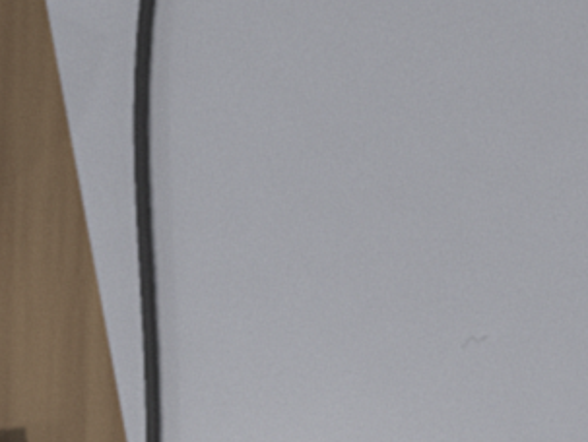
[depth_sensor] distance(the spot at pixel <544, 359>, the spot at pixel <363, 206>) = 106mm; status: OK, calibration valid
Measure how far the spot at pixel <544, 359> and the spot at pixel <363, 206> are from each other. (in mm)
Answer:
106mm
